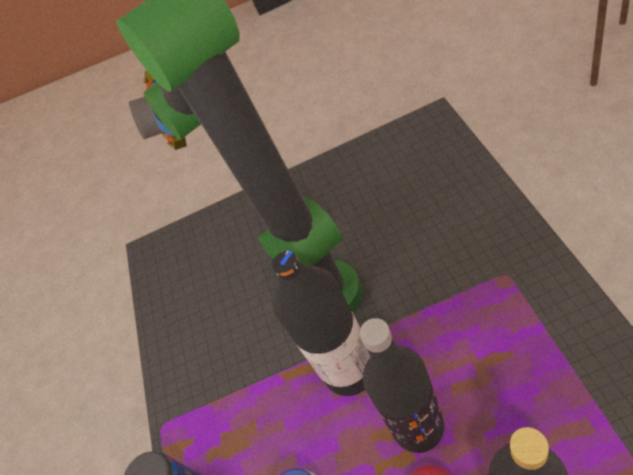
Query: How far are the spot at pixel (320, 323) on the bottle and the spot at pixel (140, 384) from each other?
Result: 1521 millimeters
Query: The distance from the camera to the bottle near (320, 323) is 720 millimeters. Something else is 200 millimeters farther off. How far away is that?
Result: 920 millimeters
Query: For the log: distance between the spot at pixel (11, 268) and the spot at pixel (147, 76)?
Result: 2042 millimeters
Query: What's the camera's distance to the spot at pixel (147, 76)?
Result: 1059 millimeters
